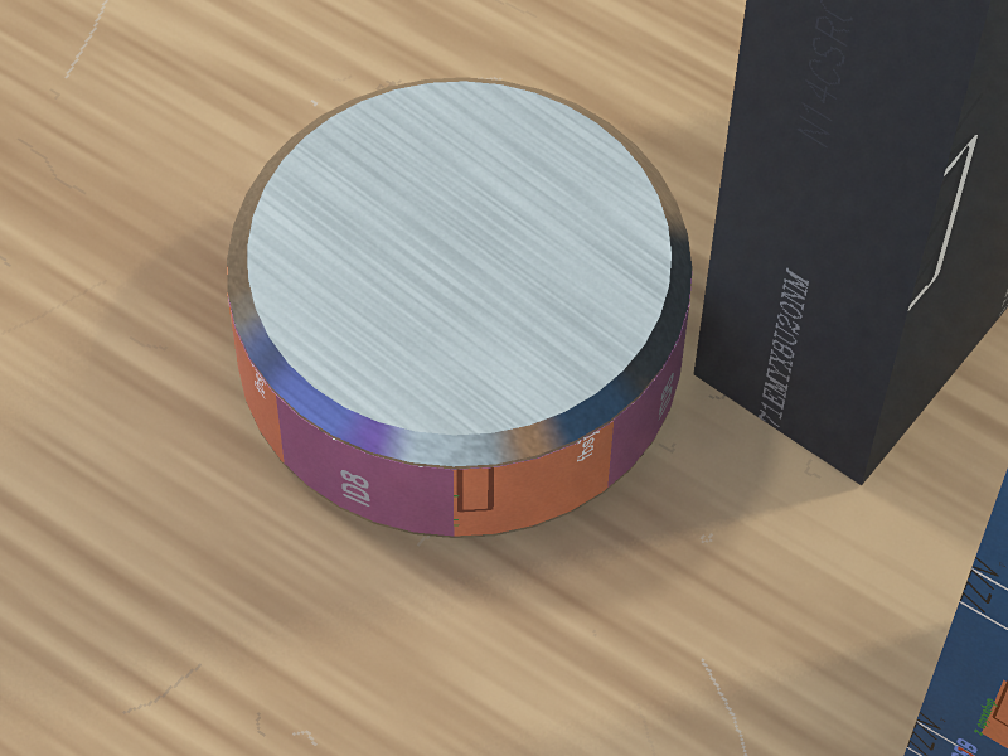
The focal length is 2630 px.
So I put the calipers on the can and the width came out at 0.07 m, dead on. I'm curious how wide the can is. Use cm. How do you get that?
Real size ≈ 7.0 cm (your figure)
There's nothing to calculate: the width is 7.0 cm.
